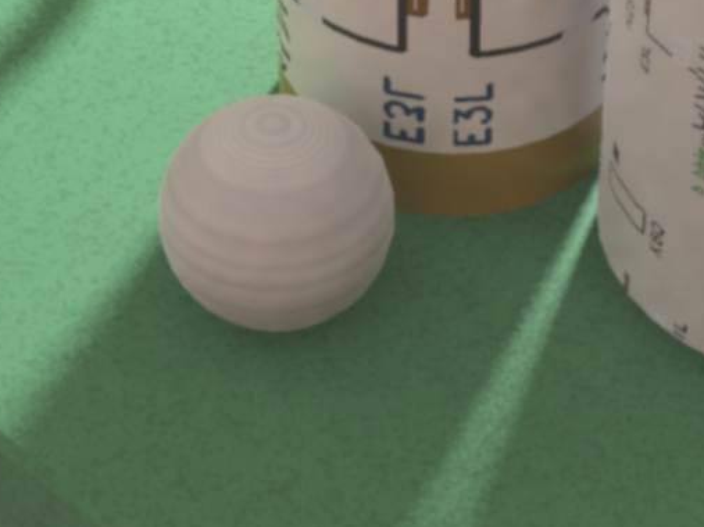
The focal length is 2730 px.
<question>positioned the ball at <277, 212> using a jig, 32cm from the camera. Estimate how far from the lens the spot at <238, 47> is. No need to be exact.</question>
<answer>Depth: 38cm.</answer>
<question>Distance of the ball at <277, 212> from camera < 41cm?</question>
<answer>Yep.</answer>
